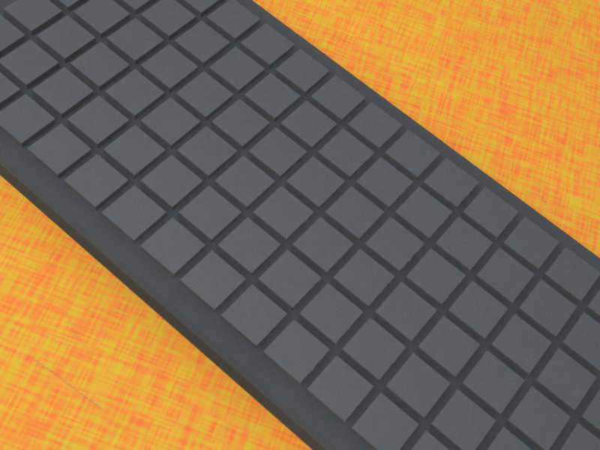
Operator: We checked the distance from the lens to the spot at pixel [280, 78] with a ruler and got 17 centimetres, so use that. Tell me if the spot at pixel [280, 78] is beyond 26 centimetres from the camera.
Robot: no
